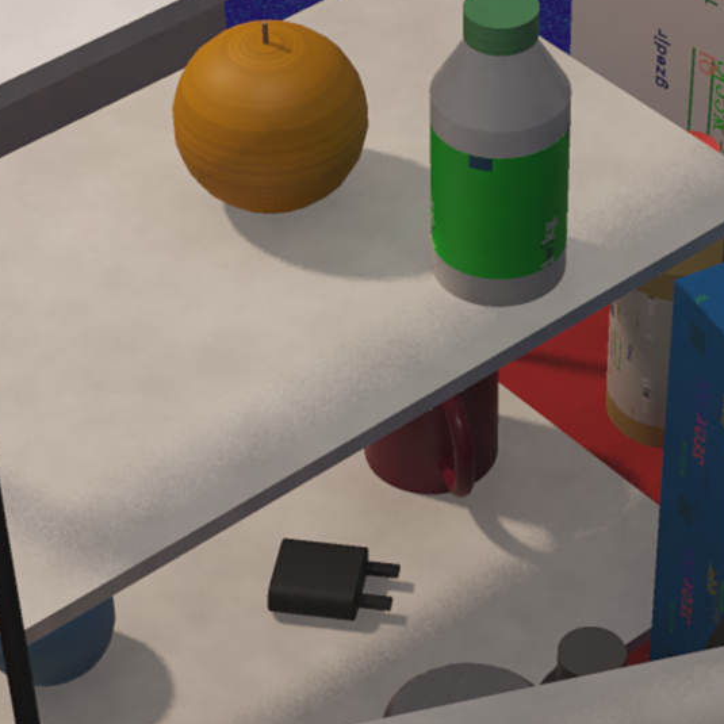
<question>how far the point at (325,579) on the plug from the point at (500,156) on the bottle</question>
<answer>0.314 meters</answer>
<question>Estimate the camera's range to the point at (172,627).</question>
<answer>1.321 meters</answer>
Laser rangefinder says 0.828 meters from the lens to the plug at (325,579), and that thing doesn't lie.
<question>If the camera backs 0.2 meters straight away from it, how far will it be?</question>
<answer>1.028 meters</answer>
